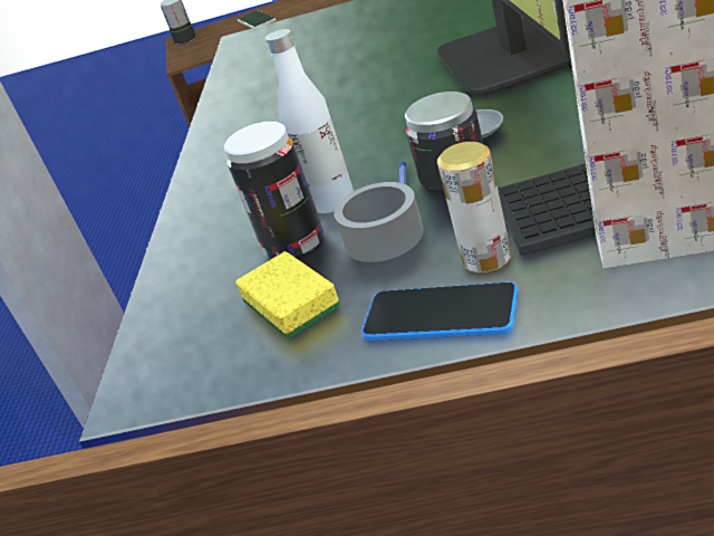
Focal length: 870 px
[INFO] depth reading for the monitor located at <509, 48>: 53 inches
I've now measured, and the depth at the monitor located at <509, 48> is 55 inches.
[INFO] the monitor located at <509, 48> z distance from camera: 55 inches
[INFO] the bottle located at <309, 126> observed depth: 43 inches
